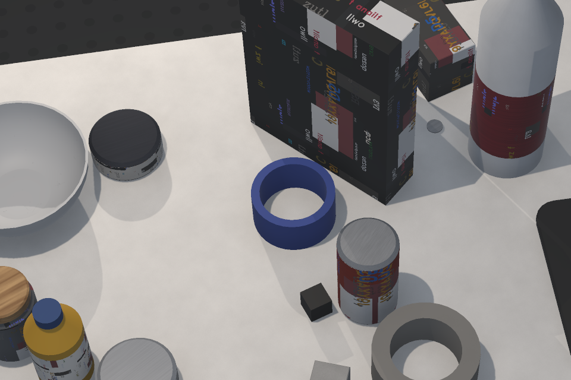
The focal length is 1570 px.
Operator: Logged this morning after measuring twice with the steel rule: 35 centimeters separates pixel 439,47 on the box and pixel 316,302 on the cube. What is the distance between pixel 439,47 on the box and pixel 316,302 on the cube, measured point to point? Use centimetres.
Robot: 35 centimeters.
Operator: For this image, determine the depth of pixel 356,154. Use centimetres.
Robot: About 177 centimeters.
